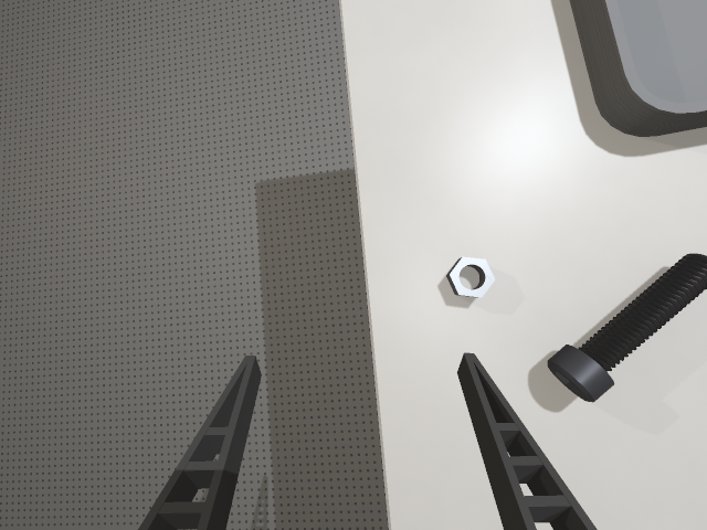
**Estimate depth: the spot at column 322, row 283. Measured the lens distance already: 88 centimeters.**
88 centimeters

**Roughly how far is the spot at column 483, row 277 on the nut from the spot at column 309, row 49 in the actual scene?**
101.2 centimeters

